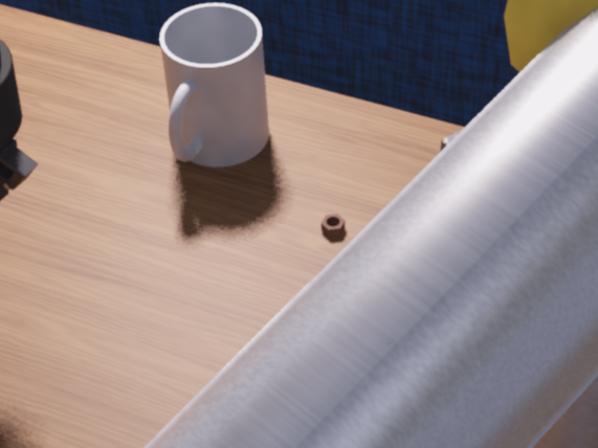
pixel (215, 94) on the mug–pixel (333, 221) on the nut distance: 0.4 ft
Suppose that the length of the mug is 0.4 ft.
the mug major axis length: 0.4 ft
